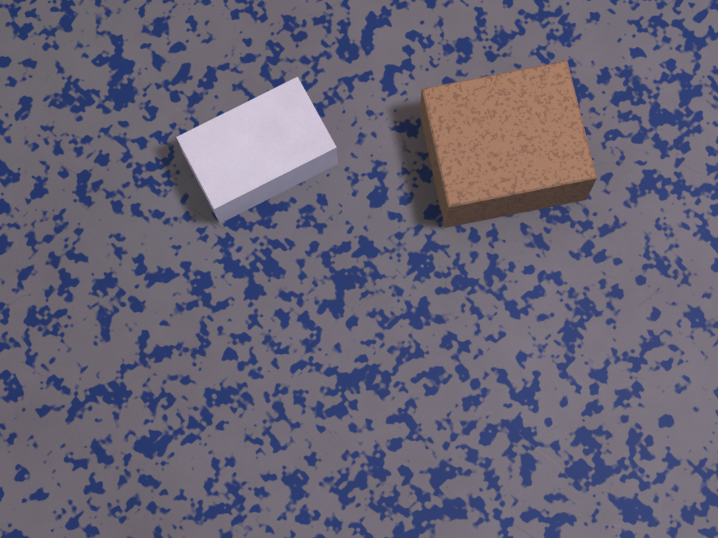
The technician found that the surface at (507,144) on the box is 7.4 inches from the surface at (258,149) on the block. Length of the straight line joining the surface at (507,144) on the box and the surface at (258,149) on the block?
7.4 inches
